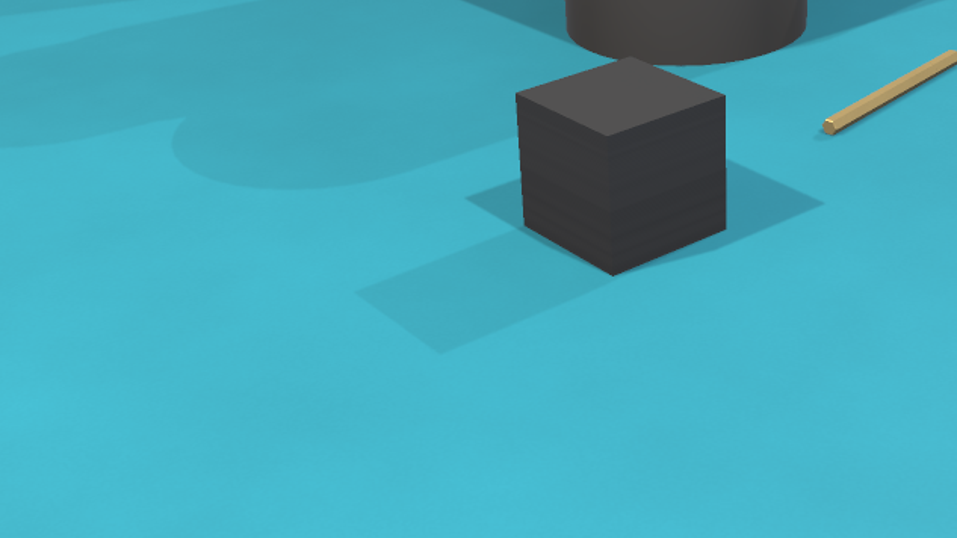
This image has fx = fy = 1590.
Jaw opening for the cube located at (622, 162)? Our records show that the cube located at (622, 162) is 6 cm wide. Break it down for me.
Real size ≈ 6.0 cm (your figure)
There's nothing to calculate: the width is 6.0 cm.
